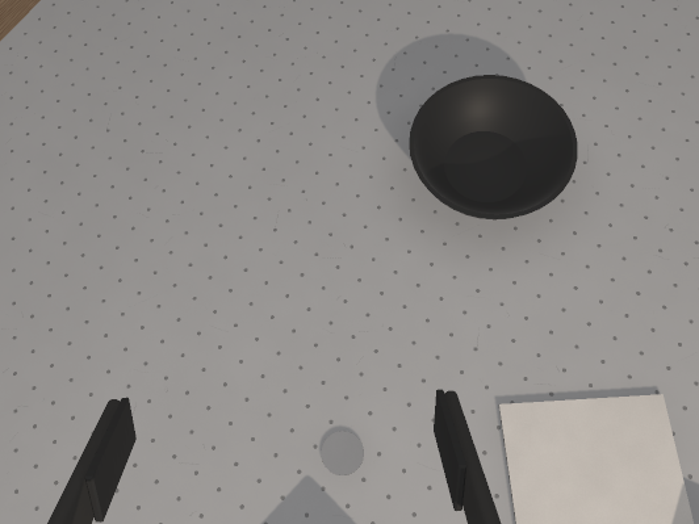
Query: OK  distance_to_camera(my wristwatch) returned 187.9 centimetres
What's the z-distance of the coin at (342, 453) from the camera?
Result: Around 35.3 centimetres
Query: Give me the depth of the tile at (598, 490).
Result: Around 33.8 centimetres
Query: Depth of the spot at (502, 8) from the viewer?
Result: Around 46.3 centimetres
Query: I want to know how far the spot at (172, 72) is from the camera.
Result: Around 45.8 centimetres
